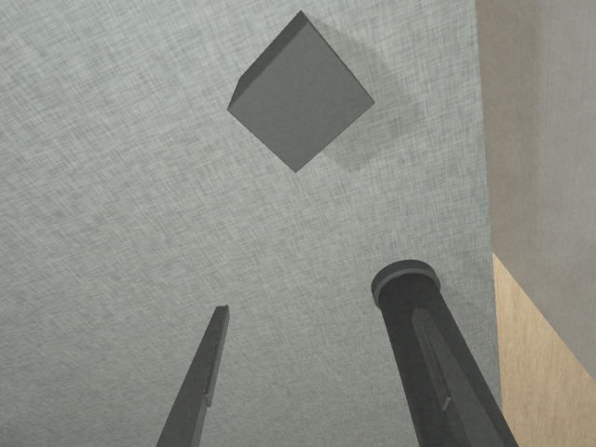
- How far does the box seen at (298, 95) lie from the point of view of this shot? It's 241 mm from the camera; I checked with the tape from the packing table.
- That's 241 mm.
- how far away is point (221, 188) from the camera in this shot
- 389 mm from the camera.
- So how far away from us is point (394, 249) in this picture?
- 450 mm from the camera.
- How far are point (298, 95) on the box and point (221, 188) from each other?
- Straight line: 178 mm.
